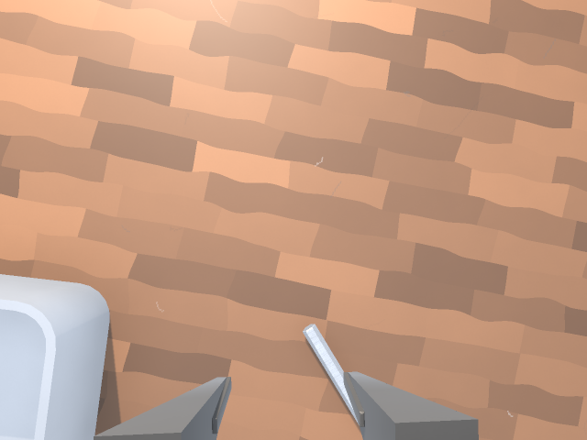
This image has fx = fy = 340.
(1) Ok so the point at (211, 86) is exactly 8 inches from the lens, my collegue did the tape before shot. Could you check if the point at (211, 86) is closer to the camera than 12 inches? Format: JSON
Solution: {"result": true}
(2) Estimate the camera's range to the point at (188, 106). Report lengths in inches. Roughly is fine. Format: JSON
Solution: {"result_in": 8}
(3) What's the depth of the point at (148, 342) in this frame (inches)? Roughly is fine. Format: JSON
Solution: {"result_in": 8}
